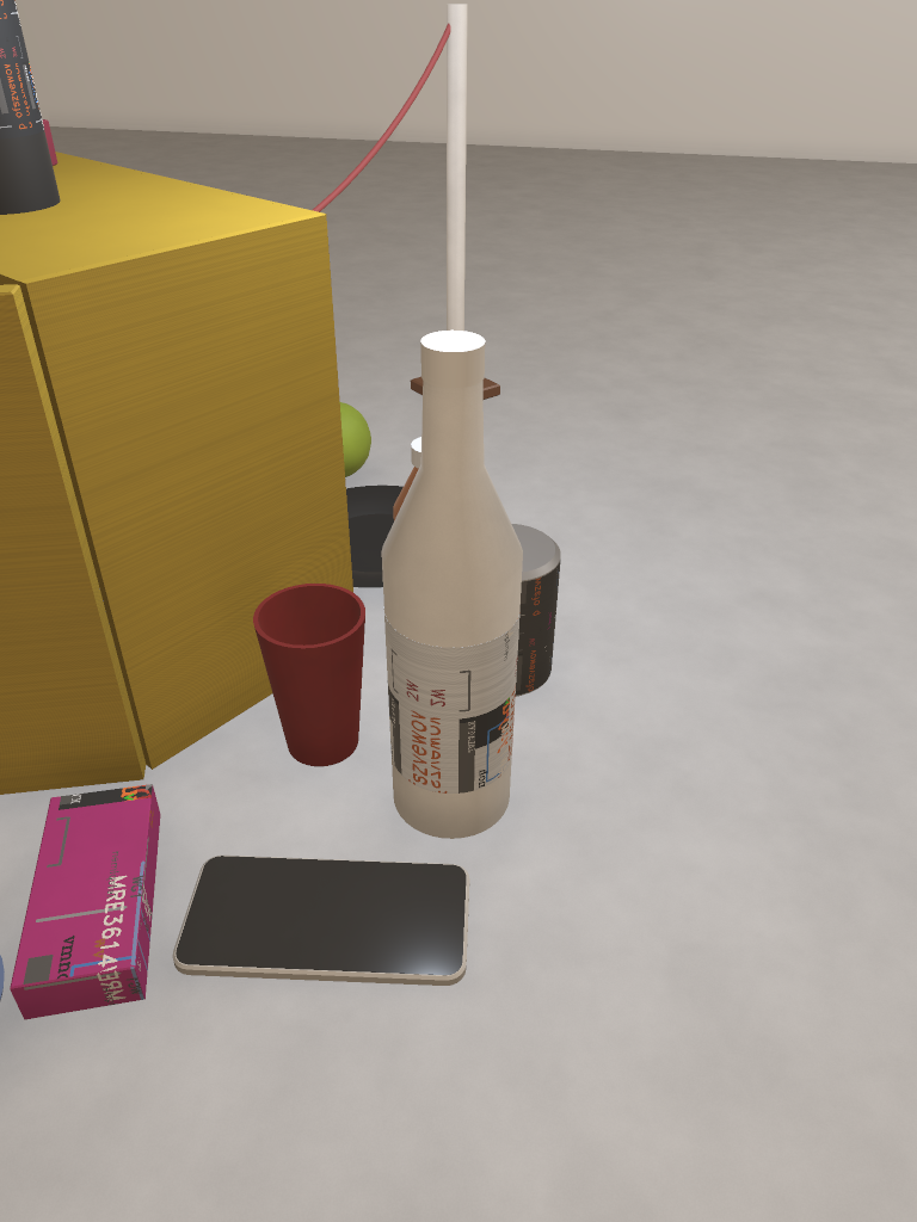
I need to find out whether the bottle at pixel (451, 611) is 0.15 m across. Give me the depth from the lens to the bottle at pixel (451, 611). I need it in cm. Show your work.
Physical span: about 7.3 cm
Edge pixels: (383, 584), (521, 584)
Apparent span = 521 - 383 = 138 px
Focal length: about 930 px
Depth = focal length * physical span / apparent span = 930 * 7.3 / 138 = 49.2 cm
